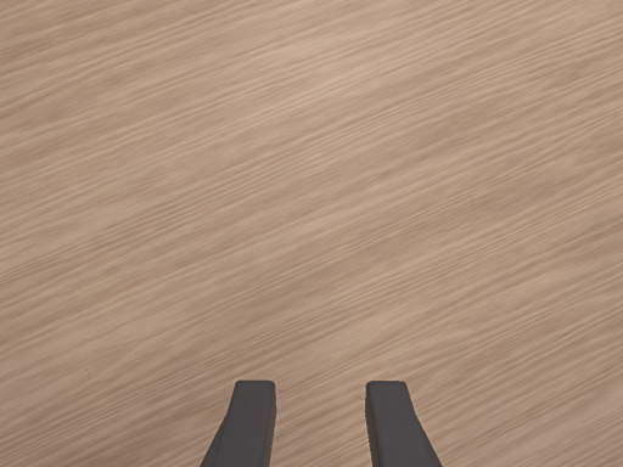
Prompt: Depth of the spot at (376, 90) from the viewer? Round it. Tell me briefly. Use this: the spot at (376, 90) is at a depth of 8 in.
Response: You said it's 8 in.

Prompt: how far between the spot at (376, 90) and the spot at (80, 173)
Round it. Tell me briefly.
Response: Straight line: 6 in.

